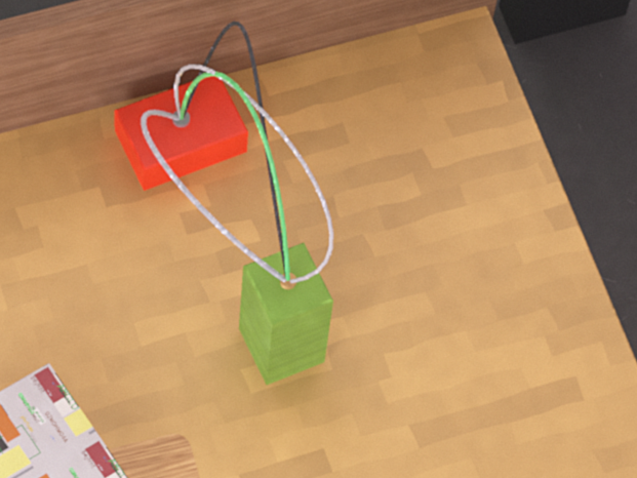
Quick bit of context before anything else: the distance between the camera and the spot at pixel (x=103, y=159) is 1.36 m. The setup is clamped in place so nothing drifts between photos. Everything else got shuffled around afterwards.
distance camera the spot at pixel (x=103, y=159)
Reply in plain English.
The stated value is 1.36 m.
